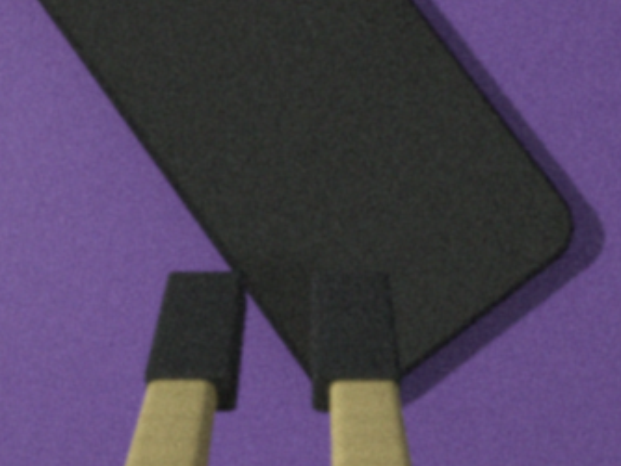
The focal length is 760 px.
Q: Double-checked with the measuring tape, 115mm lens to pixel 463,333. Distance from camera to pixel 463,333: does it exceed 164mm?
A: no
